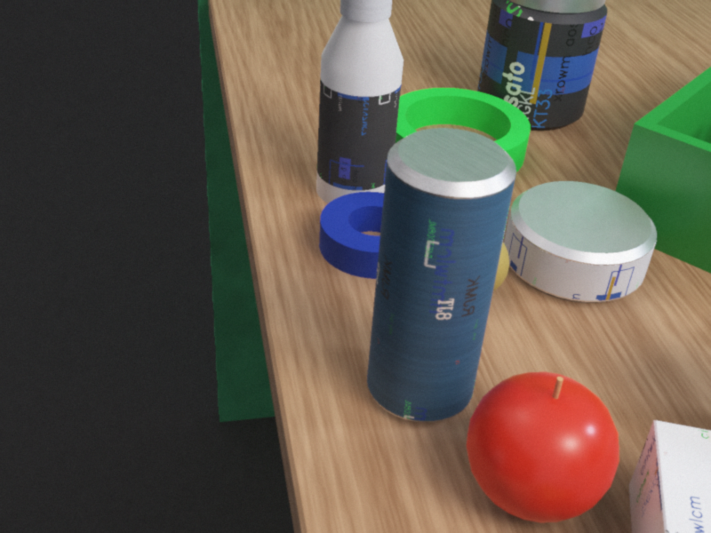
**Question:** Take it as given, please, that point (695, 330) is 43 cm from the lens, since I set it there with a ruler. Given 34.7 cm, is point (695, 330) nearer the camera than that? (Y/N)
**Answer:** N

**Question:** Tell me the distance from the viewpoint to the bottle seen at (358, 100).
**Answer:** 45.8 cm

